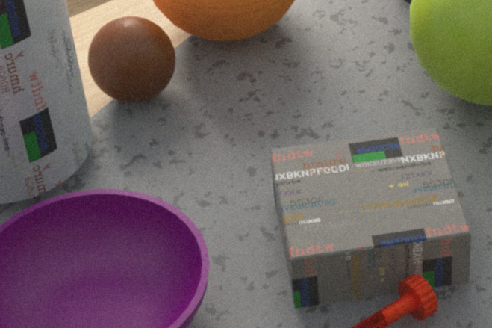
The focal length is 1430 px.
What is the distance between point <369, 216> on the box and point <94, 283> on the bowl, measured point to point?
Approx. 0.124 m

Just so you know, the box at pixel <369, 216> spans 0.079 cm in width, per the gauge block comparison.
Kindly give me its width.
Roughly 0.079 m. The 0.079 cm figure must have the wrong number or unit.

